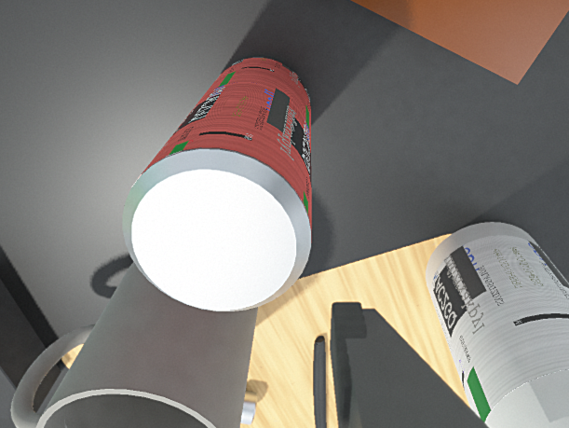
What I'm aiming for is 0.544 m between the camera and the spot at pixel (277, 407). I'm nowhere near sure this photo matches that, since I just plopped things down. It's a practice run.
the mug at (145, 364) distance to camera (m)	0.201
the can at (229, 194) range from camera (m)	0.118
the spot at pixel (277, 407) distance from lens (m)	0.355
